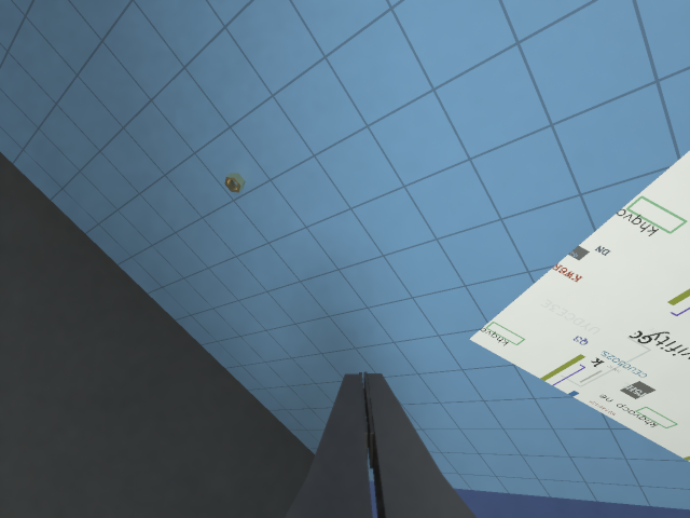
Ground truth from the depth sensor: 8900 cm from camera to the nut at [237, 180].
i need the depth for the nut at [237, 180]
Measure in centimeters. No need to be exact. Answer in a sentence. I think there's been a mix-up: it looks like 31 cm, not 8900 cm.
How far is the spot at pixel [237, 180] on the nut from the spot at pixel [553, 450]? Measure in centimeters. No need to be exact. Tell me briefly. Around 38 cm, point to point.
